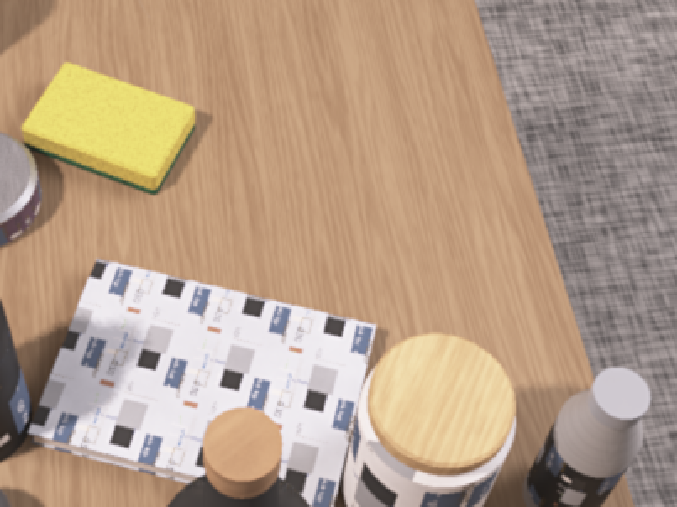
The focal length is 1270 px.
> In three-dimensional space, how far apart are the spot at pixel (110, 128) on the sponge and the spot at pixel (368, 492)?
~33.3 centimetres
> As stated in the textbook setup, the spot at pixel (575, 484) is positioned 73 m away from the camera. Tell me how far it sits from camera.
That 73 m doesn't fit this picture. I'd estimate 73.1 centimetres.
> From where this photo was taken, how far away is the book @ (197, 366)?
~81.2 centimetres
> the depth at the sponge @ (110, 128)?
~89.5 centimetres
